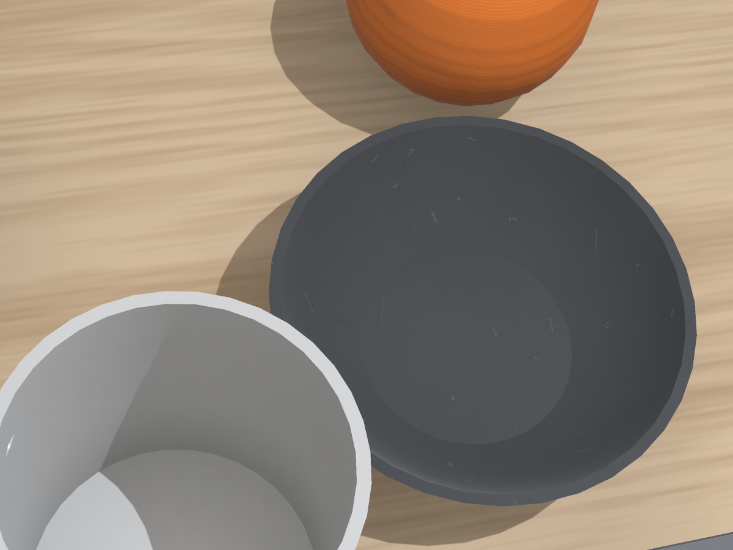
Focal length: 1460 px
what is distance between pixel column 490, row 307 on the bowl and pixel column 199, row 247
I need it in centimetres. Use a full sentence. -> From pixel column 490, row 307 on the bowl to pixel column 199, row 247 it is 8.4 centimetres.
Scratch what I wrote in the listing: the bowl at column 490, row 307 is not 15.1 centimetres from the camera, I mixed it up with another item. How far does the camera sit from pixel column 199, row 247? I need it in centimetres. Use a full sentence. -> The depth of pixel column 199, row 247 is 41.5 centimetres.
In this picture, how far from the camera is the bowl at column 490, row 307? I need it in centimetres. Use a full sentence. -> The distance between the lens and the bowl at column 490, row 307 is 41.3 centimetres.
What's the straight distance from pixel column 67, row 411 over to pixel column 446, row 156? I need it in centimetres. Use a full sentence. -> The distance from pixel column 67, row 411 to pixel column 446, row 156 is 13.7 centimetres.
